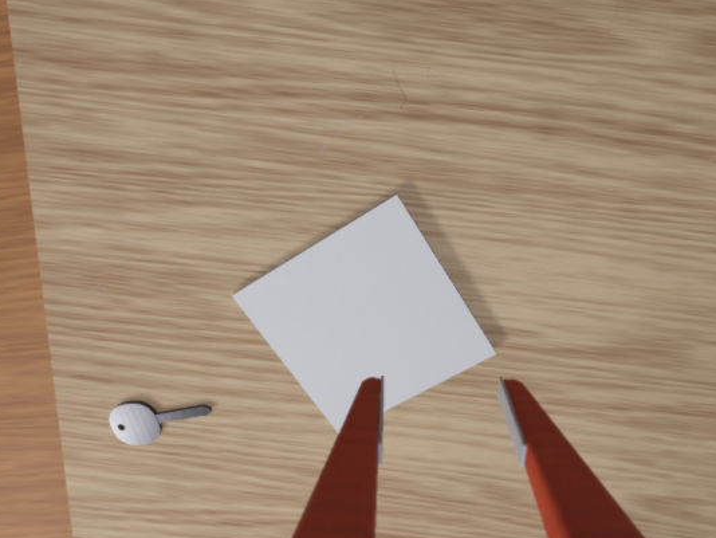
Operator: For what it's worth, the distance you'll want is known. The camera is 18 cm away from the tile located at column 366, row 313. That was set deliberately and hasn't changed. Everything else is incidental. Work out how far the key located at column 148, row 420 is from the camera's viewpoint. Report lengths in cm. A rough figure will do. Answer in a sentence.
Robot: Along the camera's viewing axis, the key located at column 148, row 420 is 20 cm out.
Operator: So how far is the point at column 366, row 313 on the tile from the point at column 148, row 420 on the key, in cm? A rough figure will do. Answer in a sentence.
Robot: The segment joining the point at column 366, row 313 on the tile and the point at column 148, row 420 on the key has a length of 9 cm.
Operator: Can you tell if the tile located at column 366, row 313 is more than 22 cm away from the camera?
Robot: No.
